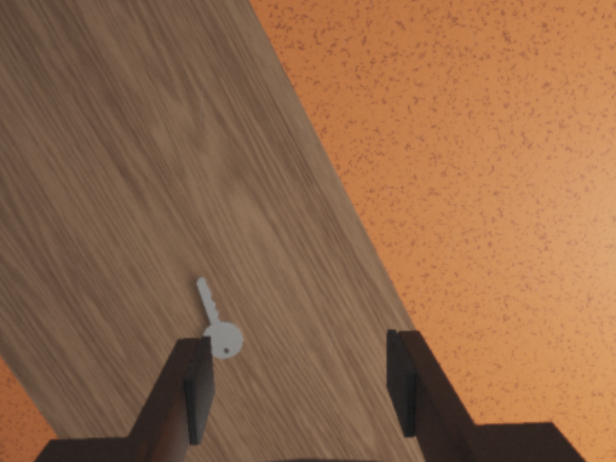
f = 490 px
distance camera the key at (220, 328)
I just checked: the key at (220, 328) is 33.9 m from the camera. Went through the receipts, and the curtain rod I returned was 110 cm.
About 33.9 cm, going by the photo. Is 33.9 m a typo?
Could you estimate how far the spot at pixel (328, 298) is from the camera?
33.9 cm
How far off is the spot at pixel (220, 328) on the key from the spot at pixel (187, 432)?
23.4 cm
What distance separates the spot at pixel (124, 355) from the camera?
34.5 cm
